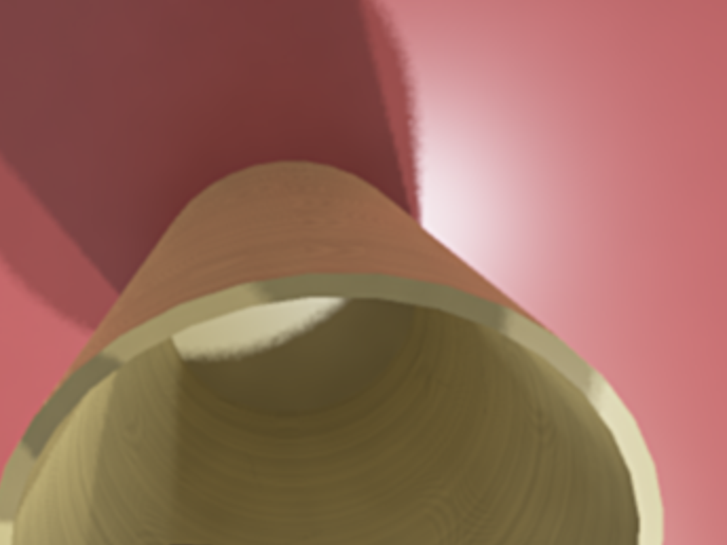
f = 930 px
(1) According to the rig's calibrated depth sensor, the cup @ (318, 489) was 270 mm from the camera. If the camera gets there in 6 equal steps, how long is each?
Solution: That comes to 45 mm.
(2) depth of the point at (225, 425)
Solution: It's 285 mm away.
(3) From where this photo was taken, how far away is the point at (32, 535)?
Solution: The camera is 169 mm from the point at (32, 535).
